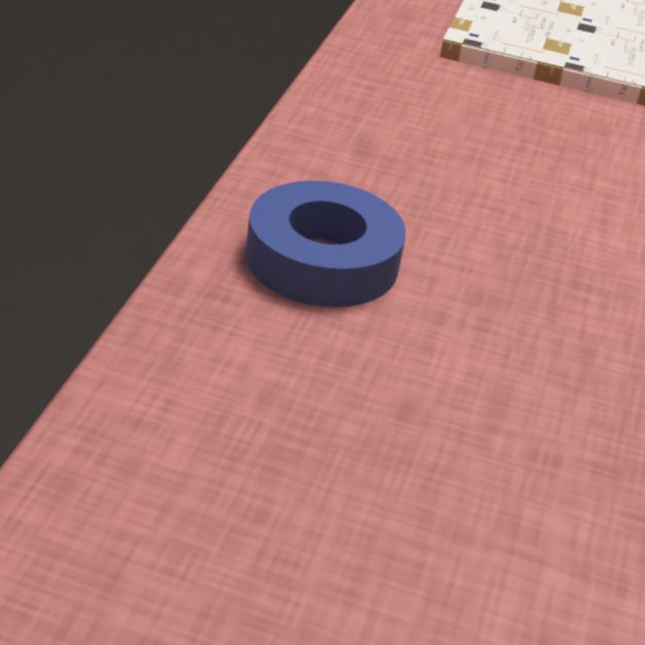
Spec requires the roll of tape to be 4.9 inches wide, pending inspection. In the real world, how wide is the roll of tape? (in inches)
About 2.4 inches
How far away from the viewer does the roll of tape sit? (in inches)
About 19.8 inches
